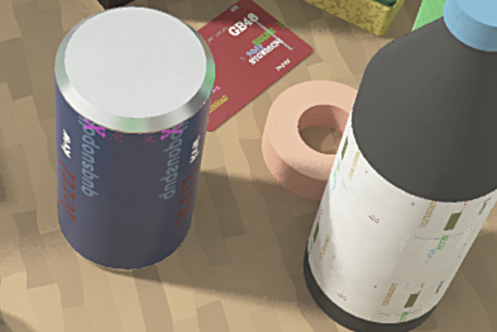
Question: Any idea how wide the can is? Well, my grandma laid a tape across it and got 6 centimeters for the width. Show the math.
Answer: Actual size = 6.0 cm, as given
No estimate is needed, so the answer is 6.0 cm.
